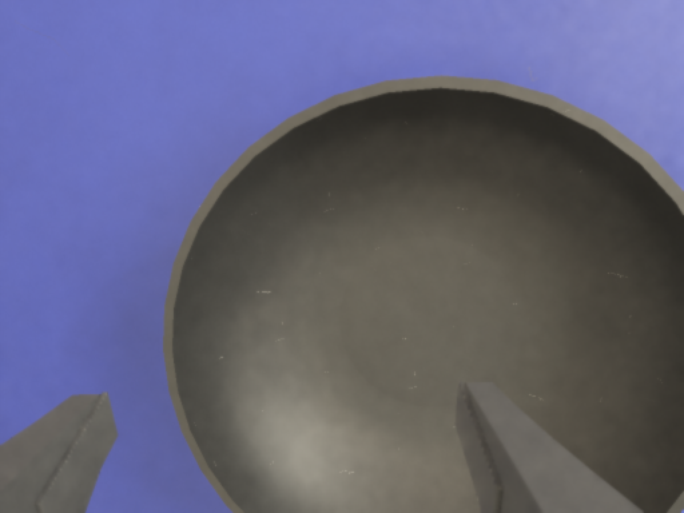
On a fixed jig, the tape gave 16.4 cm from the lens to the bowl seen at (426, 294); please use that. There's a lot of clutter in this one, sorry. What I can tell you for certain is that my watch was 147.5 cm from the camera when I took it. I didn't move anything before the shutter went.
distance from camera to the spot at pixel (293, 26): 15.8 cm
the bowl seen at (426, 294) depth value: 16.4 cm
